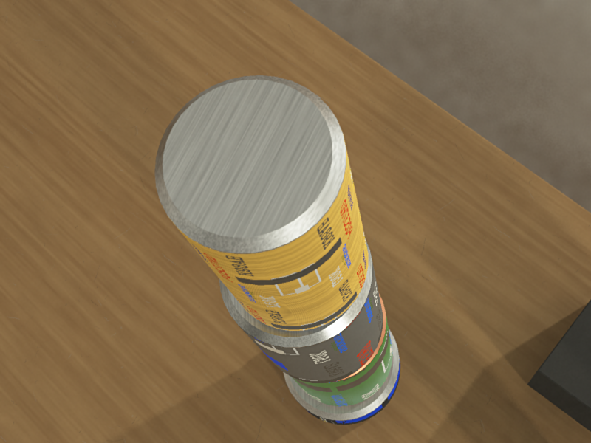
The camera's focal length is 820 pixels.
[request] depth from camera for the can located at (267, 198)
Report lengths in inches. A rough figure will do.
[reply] 10
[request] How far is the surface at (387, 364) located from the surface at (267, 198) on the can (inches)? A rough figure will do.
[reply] 12
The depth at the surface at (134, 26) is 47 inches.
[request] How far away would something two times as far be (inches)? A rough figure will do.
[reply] 94
